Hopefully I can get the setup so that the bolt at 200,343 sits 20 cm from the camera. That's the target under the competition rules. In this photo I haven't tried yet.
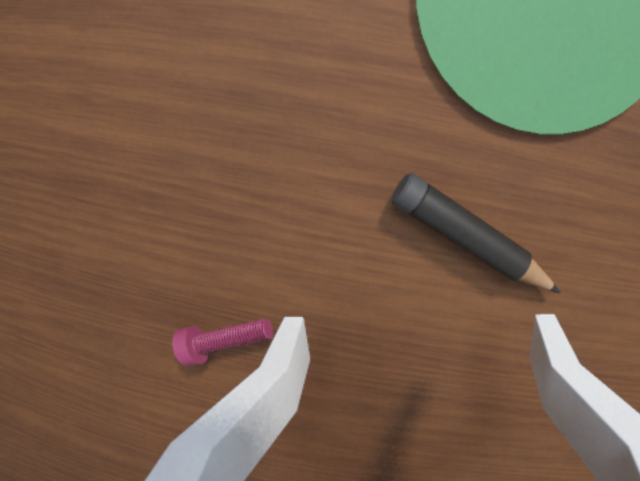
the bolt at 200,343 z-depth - 23 cm
